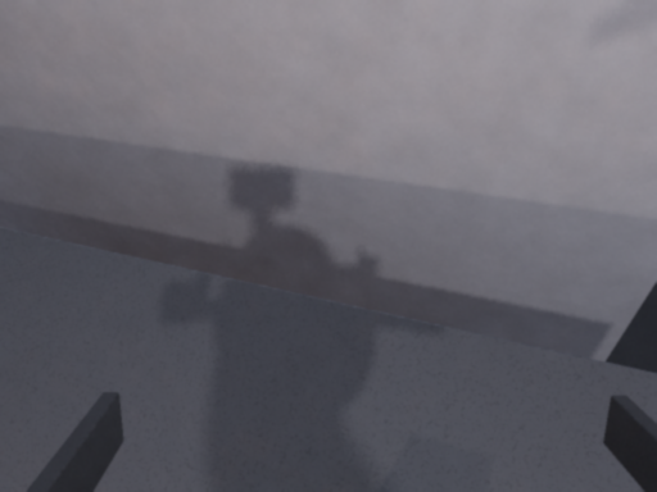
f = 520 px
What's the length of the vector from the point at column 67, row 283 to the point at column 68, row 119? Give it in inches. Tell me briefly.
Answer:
Around 22.5 in, point to point.
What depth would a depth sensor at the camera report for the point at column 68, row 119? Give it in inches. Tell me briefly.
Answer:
Roughly 34.8 in from the viewpoint.
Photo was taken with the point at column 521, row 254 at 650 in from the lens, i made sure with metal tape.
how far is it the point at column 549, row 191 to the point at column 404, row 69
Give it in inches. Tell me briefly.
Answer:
About 9.7 in, straight-line.
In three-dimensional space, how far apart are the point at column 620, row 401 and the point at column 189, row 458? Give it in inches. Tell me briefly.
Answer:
Straight line: 11.1 in.
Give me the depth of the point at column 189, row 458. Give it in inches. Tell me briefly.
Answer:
12.7 in.
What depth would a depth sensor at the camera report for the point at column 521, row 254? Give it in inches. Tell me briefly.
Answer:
Roughly 30.5 in. The 650 in figure must have the wrong number or unit.
